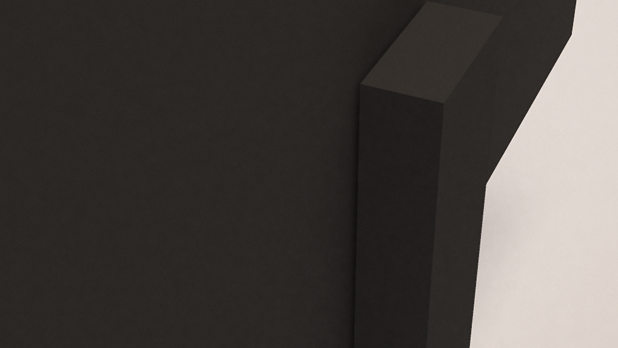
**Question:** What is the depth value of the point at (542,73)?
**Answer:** About 0.594 m.

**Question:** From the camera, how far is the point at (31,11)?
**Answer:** Depth: 0.186 m.

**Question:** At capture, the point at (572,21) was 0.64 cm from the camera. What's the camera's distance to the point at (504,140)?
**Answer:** The depth is 0.549 m.

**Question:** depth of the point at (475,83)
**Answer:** About 0.354 m.

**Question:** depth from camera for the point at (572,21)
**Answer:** I think there's been a mix-up: it looks like 0.638 m, not 0.64 cm.

